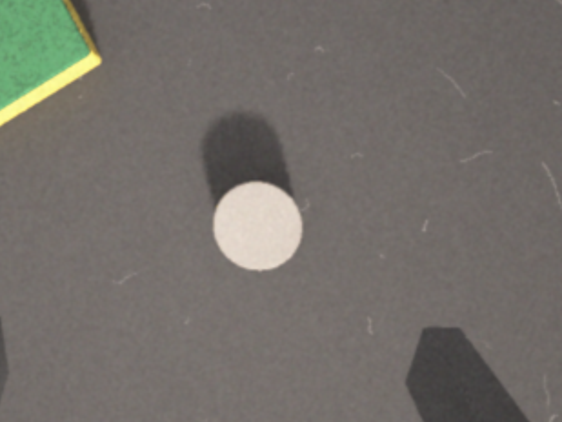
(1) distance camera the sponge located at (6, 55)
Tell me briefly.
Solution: About 27.4 centimeters from the camera.
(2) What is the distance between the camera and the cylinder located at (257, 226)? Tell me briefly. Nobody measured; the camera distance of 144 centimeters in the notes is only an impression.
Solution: Looks like 28.1 centimeters.
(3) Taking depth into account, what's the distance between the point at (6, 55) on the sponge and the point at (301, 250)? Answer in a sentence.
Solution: It's about 20.8 centimeters.
